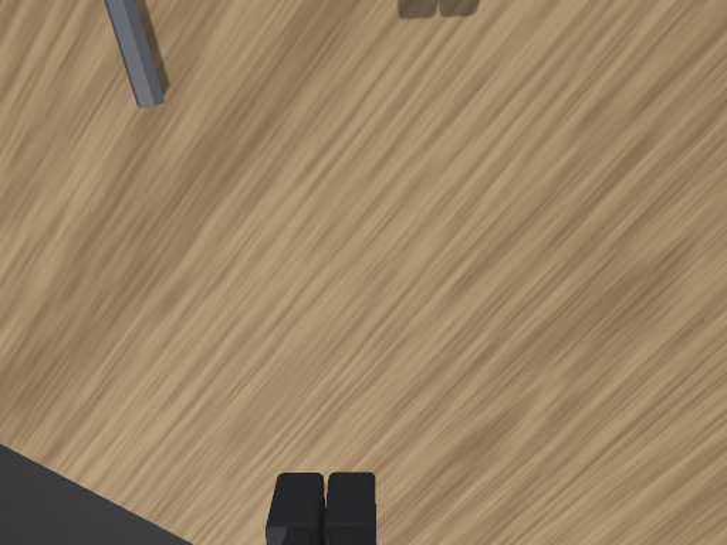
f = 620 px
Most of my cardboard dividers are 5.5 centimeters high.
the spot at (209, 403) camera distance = 22 centimeters.
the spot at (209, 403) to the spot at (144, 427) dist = 2.7 centimeters.
